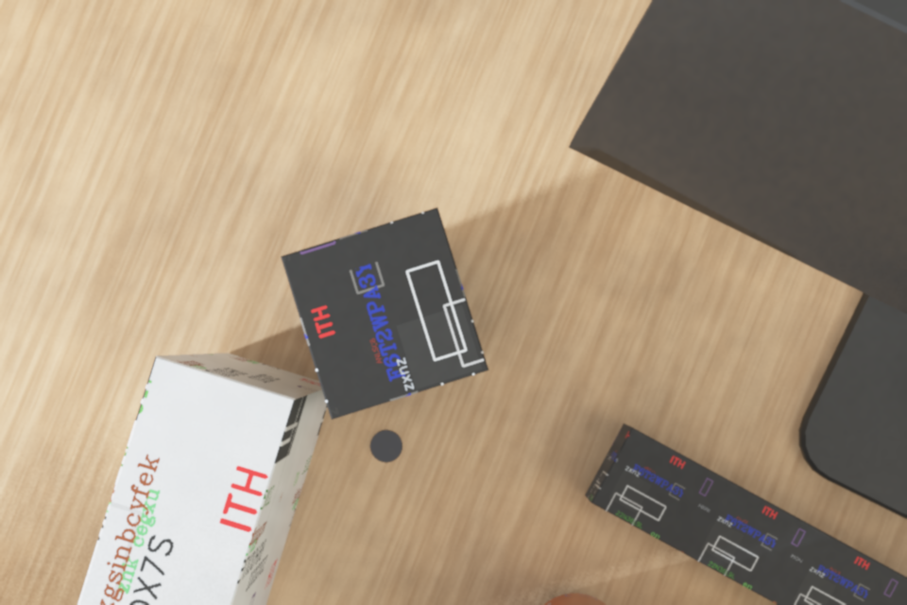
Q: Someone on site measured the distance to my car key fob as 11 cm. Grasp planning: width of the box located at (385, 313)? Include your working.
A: Distance from the camera ≈ 62.5 cm
Edges: (306, 337), (462, 289)
Size in pixels = sqrt((462 - 306)^2 + (337 - 289)^2) = 163 px
Focal length ≈ 1490 px
Actual size = distance from the camera * size in pixels / focal length = 62.5 * 163 / 1490 = 6.8 cm
